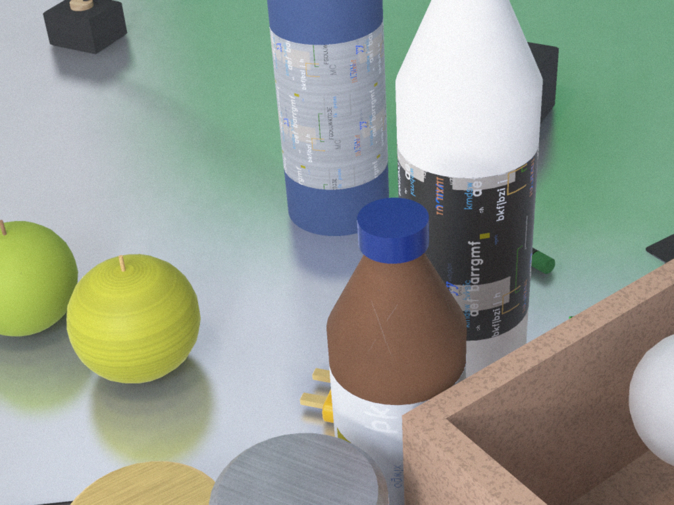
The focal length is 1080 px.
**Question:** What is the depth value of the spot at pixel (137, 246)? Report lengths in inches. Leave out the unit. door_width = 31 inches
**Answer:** 30.6

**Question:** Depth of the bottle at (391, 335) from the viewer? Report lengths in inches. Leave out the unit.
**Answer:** 17.9

